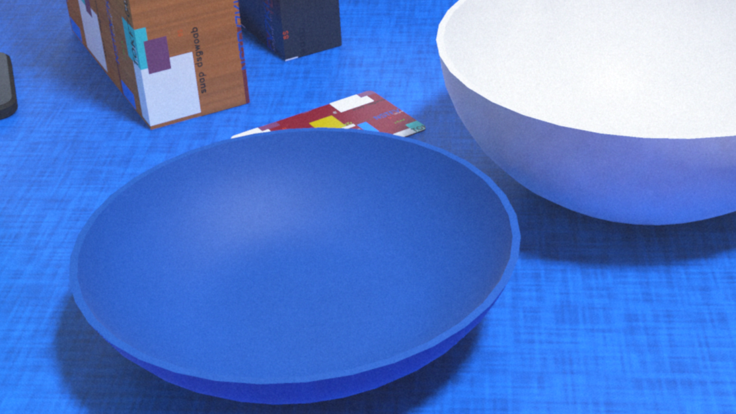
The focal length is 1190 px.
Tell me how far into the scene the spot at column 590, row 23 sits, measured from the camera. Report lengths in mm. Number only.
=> 604
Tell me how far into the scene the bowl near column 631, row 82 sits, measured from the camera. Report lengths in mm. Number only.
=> 601
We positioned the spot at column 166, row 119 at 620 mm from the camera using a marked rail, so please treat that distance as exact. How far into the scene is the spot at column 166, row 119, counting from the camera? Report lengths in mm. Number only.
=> 620
